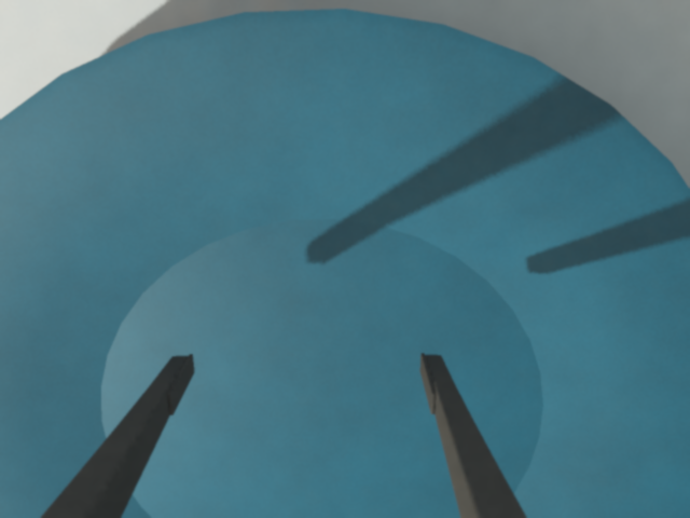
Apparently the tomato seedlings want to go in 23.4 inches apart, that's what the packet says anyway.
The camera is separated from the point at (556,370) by 6.9 inches.
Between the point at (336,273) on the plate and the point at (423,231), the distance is 1.1 inches.
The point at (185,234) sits 6.2 inches from the camera.
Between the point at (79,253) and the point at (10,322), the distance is 1.2 inches.
